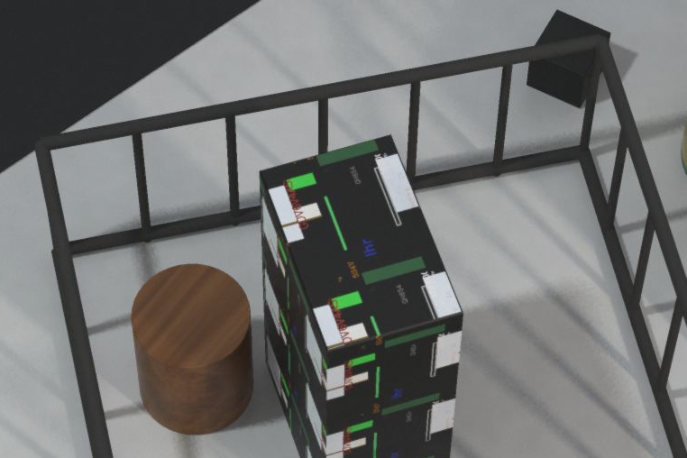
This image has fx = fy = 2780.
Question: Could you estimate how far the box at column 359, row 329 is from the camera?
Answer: 1.21 meters

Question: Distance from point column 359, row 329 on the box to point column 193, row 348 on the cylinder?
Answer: 0.15 meters

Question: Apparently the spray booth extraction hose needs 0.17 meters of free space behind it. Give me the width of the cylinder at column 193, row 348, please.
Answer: 0.06 meters

